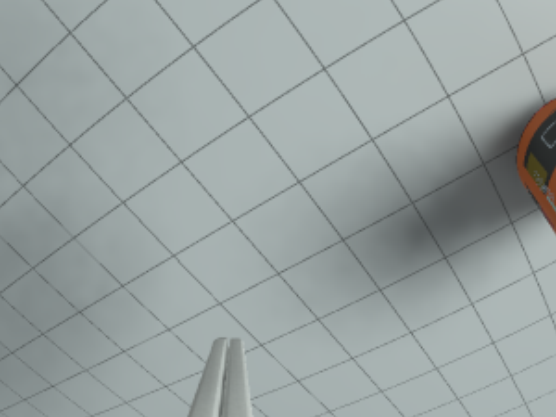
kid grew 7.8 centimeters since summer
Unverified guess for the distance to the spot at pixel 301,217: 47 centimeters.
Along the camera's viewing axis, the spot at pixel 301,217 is 23 centimeters out.
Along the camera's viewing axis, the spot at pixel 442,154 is 21.1 centimeters out.
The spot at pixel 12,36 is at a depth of 18.9 centimeters.
